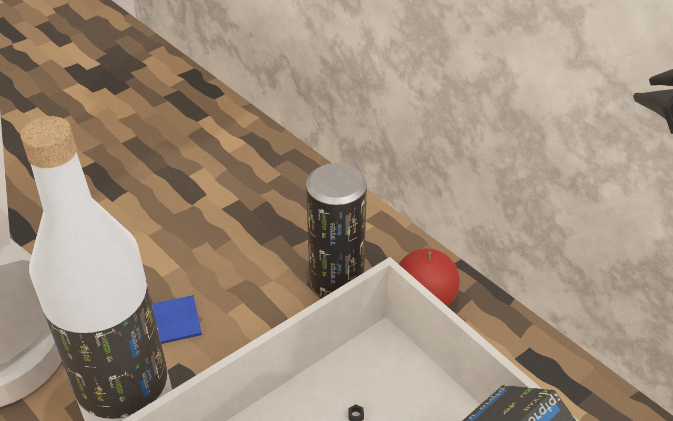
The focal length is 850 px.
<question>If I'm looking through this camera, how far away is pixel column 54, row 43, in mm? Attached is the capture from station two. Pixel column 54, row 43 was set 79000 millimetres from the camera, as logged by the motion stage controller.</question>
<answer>I think there's been a mix-up: it looks like 1137 millimetres, not 79000 millimetres.</answer>
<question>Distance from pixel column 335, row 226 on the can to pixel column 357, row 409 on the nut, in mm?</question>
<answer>157 millimetres</answer>
